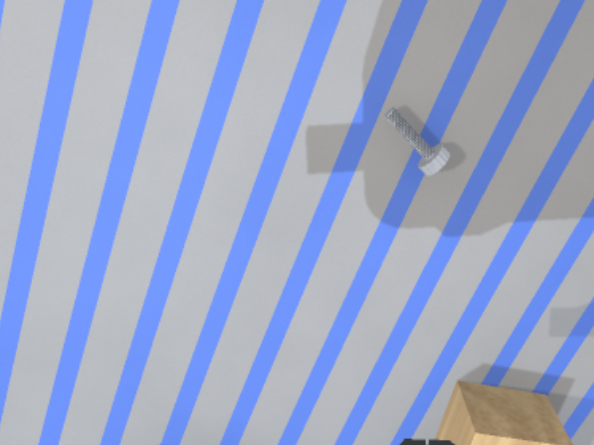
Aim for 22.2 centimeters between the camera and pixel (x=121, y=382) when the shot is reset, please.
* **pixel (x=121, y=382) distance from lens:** 22.8 centimeters.
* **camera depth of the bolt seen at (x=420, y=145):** 18.8 centimeters.
